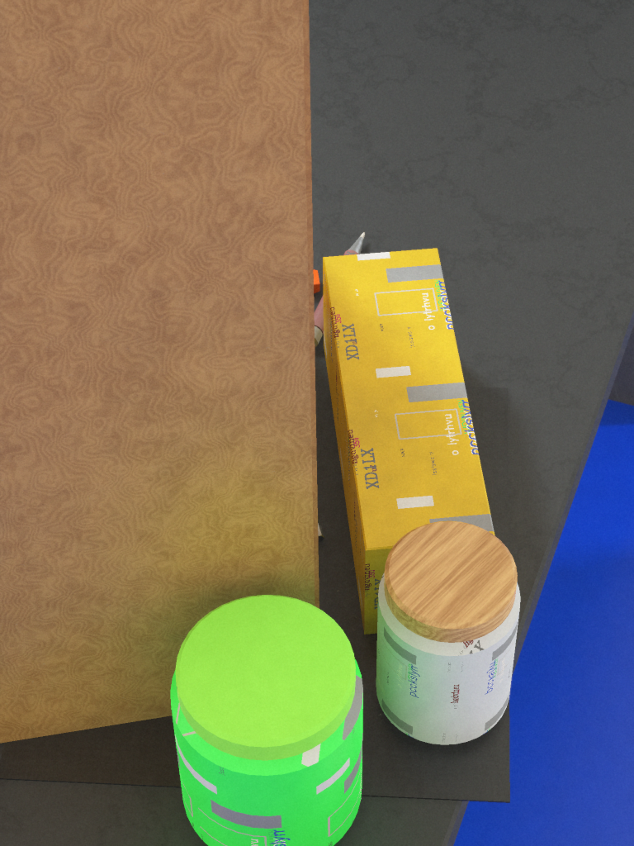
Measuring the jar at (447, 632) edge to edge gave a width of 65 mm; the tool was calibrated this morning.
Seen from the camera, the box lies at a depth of 1005 mm.
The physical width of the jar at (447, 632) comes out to 65 mm.
